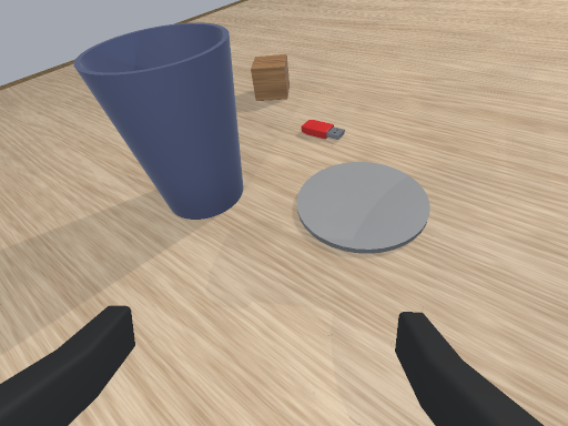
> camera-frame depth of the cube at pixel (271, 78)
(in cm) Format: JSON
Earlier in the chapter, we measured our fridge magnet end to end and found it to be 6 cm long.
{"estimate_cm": 34.5}
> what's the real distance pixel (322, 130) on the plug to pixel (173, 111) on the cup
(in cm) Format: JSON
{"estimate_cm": 15.5}
